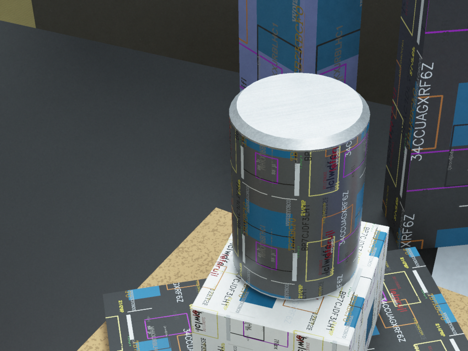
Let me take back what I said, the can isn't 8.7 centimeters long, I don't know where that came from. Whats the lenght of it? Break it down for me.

Distance ~ 50.2 cm
Edge pixels: (284, 299), (302, 73)
Size in pixels = sqrt((302 - 284)**2 + (299 - 73)**2) = 227 px
Focal length ~ 910 px
True size = distance * size in pixels / focal length = 50.2 * 227 / 910 = 12.5 cm
